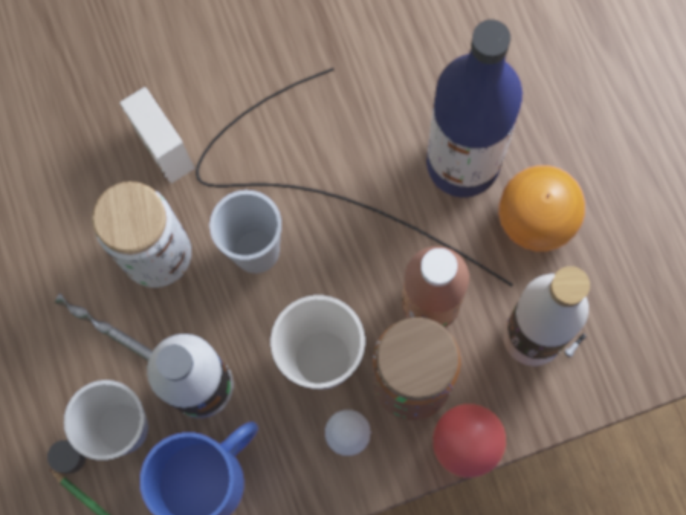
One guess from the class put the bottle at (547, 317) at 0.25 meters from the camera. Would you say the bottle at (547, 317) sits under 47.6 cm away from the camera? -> no
